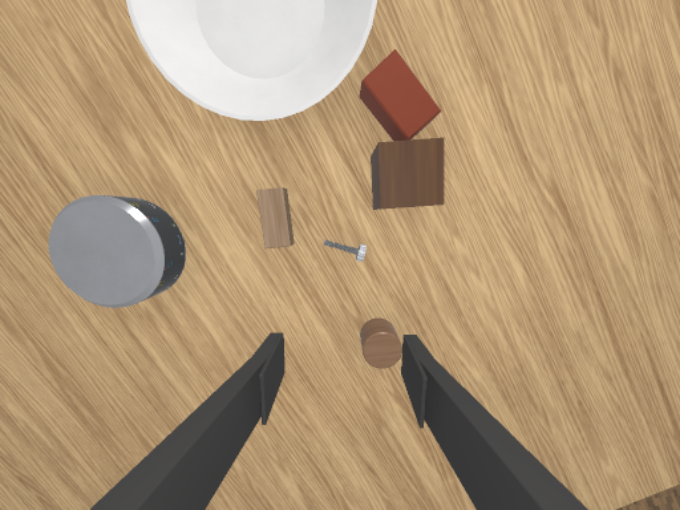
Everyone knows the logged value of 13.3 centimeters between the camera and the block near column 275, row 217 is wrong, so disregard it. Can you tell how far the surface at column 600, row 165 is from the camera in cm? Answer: about 20.2 centimeters
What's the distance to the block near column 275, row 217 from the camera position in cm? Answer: about 19.4 centimeters
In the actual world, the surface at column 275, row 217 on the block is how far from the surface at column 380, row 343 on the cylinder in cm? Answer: about 13 centimeters
